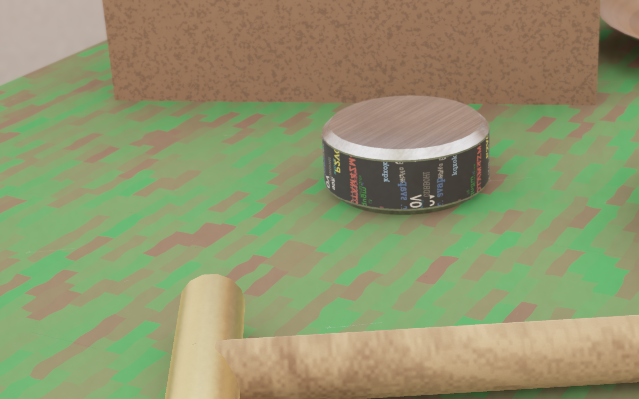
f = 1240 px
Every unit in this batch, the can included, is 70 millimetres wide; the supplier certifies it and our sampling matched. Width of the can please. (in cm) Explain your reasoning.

Physical span = 7.0 cm (as stated)
There's nothing to calculate: the width is 7.0 cm.
